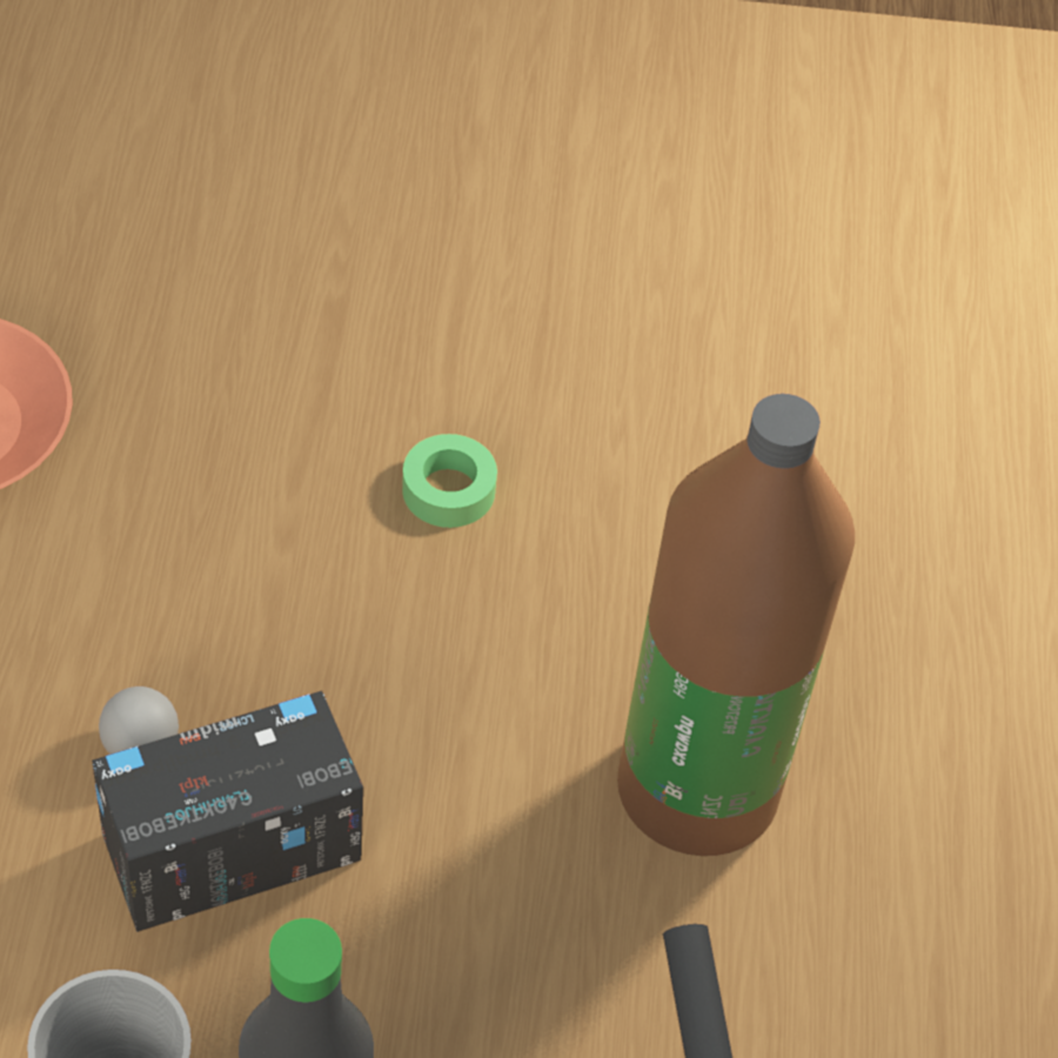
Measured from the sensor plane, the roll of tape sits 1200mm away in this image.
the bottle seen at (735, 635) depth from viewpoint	965mm
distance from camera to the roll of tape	1200mm
